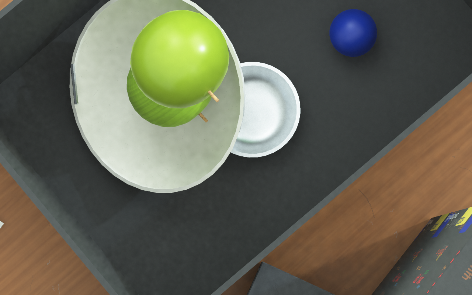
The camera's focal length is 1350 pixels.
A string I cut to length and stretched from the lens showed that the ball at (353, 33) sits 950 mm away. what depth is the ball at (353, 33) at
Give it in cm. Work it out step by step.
Distance = 95.0 cm (your figure)
Answer: 95.0 cm
